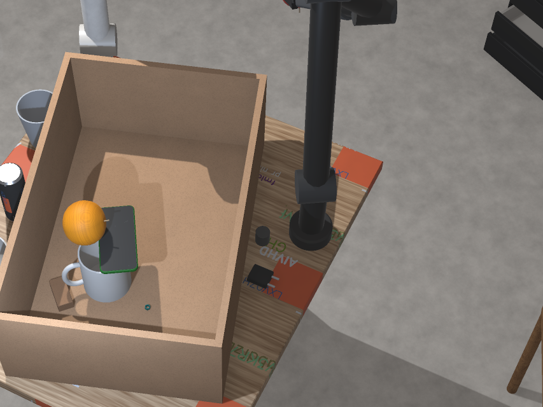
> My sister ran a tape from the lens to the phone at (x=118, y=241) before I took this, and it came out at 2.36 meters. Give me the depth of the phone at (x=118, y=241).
2.36 meters
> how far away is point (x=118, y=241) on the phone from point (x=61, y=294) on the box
0.18 meters
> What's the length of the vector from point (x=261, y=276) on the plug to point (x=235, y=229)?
0.23 meters
